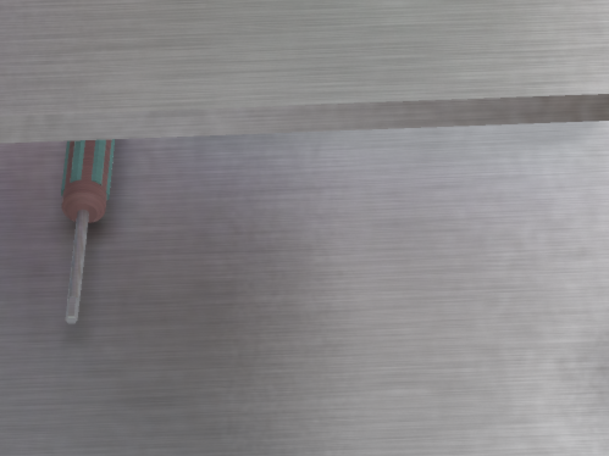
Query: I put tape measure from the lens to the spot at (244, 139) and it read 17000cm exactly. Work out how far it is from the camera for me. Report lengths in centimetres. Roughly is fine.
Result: About 108cm, going by the photo. Is 17000cm a typo?
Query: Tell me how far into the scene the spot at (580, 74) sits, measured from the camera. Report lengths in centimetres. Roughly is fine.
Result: About 83cm.
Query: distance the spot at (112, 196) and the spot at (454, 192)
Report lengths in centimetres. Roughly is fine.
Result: About 13cm.
